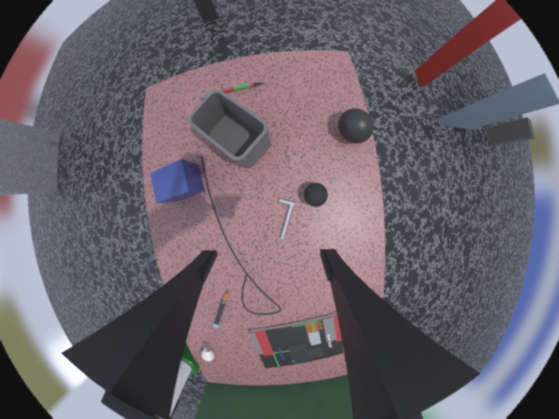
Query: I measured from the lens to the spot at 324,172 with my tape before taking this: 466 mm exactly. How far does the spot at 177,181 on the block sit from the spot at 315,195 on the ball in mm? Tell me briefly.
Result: 305 mm
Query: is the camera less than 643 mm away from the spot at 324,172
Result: Yep.
